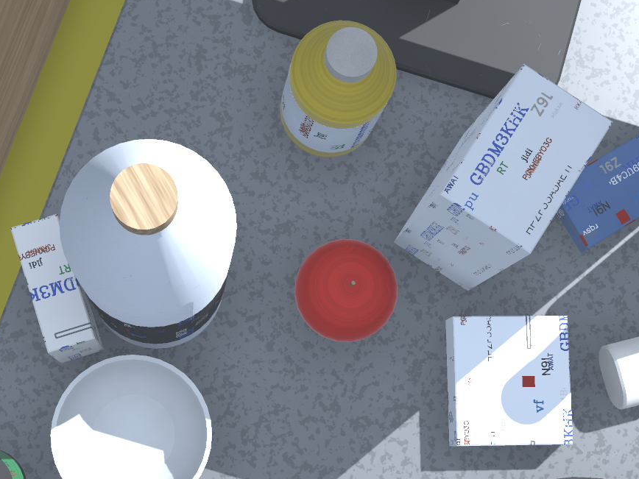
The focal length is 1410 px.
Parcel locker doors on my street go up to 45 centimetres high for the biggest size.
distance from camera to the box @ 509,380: 91.3 centimetres.
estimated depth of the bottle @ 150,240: 64.7 centimetres.
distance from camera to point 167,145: 70.1 centimetres.
